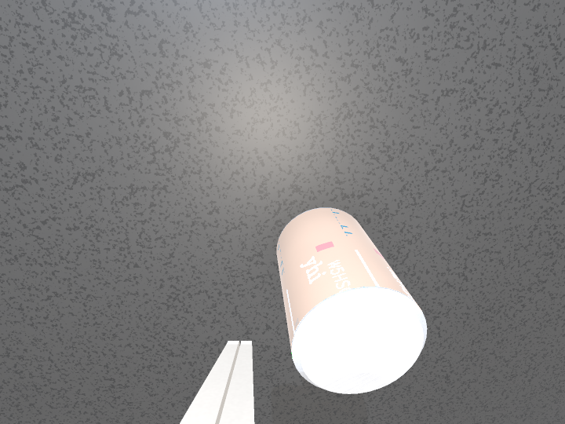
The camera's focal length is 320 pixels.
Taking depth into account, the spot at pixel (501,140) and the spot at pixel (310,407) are 317 mm apart.
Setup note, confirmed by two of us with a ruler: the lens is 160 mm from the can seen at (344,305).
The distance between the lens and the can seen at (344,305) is 160 mm.
